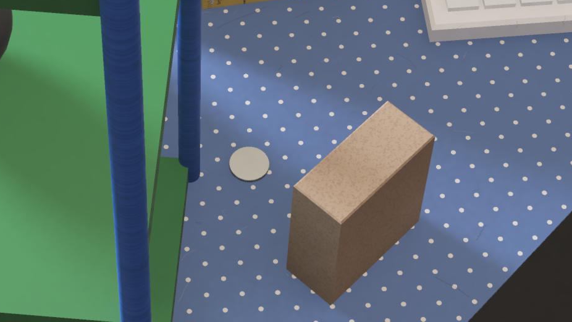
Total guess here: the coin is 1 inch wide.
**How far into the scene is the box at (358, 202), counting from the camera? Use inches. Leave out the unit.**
31

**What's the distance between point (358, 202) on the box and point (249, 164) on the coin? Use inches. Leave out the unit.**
4.2

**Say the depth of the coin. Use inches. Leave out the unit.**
34.8

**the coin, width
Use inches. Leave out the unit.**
0.8

